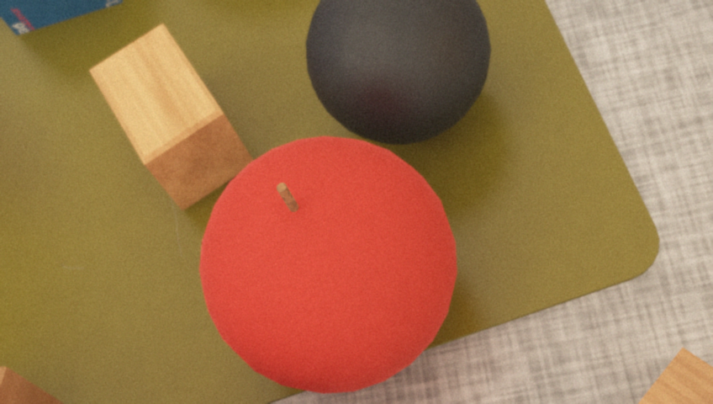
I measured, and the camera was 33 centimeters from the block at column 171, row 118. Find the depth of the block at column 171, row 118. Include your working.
Distance from the camera ≈ 33.0 cm (your figure)
No estimate is needed, so the answer is 33.0 cm.
